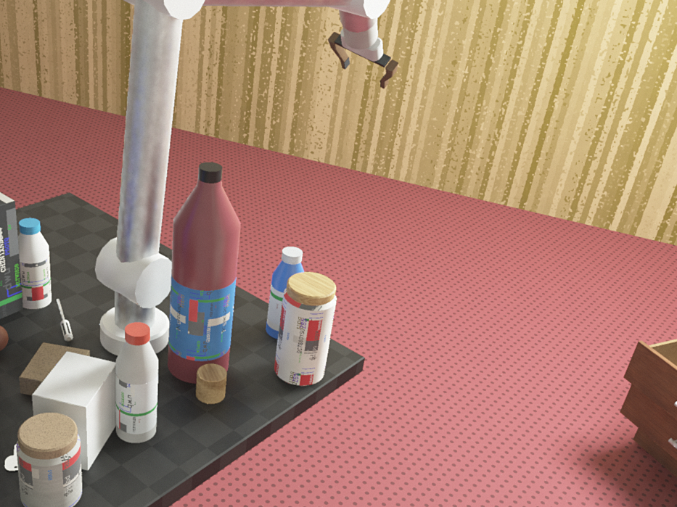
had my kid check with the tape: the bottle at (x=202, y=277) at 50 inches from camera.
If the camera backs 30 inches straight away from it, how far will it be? 80 inches
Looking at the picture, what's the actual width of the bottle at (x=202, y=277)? 4.1 inches
